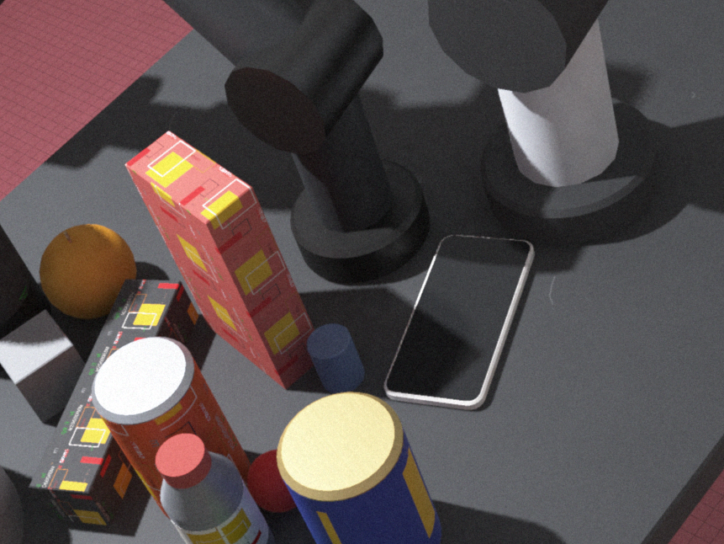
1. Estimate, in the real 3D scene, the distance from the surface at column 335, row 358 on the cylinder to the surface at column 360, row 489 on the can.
6.8 inches
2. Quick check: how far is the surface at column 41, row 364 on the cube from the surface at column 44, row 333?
1.1 inches
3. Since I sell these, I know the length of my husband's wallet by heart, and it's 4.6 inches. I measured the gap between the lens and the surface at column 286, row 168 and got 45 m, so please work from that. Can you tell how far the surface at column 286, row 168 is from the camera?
About 44.8 inches, going by the photo. Is 45 m a typo?
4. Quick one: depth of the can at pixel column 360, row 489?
30.7 inches
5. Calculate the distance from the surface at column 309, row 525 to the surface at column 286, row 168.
15.3 inches
